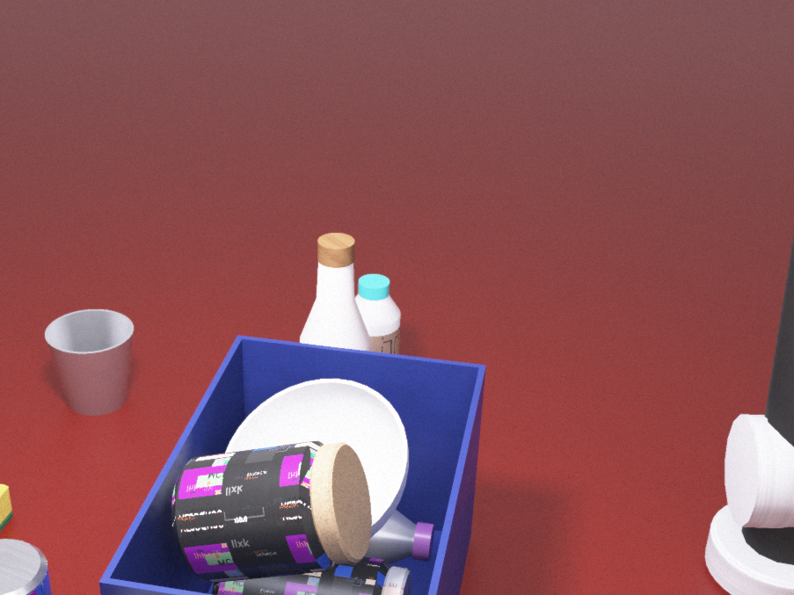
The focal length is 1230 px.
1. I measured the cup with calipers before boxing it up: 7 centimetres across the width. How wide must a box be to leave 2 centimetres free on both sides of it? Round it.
That comes to 11 centimetres.
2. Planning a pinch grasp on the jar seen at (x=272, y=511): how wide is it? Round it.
The jar seen at (x=272, y=511) measures 8 centimetres across.
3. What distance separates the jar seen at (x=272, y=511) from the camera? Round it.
The distance between the lens and the jar seen at (x=272, y=511) is 77 centimetres.
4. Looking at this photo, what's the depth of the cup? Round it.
The range from the camera to the cup is 115 centimetres.
